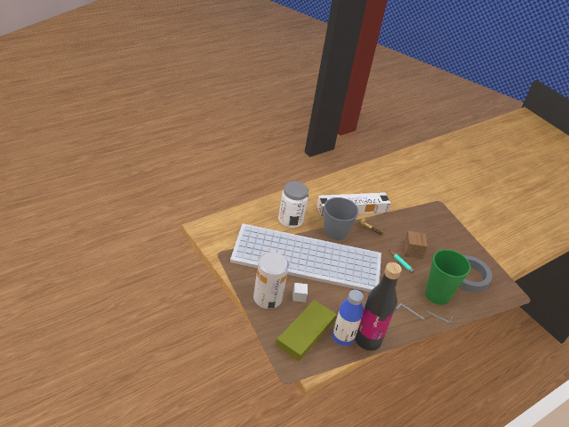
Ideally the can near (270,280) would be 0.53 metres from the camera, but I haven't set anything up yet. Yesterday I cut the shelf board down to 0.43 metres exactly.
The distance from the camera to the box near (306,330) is 1.33 metres.
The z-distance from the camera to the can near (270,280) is 1.32 metres.
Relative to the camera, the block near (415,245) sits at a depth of 1.54 metres.
